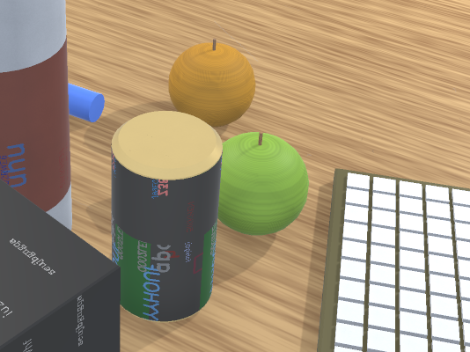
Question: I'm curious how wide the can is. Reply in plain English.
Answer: Somewhere near 2.5 inches.

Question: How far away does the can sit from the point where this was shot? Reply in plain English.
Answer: It's 20.7 inches away.

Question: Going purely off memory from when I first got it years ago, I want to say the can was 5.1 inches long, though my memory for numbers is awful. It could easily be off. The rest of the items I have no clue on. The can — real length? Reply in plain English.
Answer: It's about 5.2 inches long.

